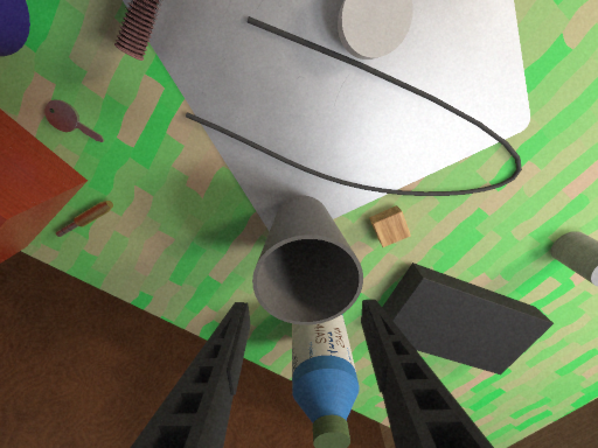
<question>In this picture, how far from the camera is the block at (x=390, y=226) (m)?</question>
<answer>0.29</answer>
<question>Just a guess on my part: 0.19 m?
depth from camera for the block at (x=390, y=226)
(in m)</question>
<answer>0.29</answer>
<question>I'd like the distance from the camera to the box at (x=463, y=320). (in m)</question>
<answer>0.33</answer>
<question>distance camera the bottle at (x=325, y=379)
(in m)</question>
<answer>0.26</answer>
